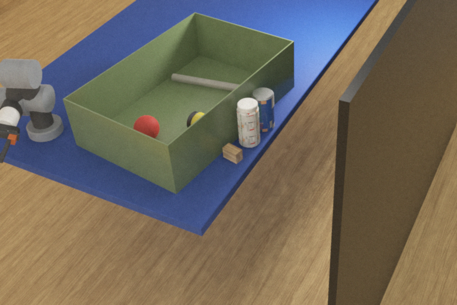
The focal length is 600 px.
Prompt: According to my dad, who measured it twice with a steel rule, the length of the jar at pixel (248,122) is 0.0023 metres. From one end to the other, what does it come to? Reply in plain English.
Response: About 0.15 metres, going by the photo. Is 0.0023 metres a typo?

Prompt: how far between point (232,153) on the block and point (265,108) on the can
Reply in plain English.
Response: approx 0.17 metres

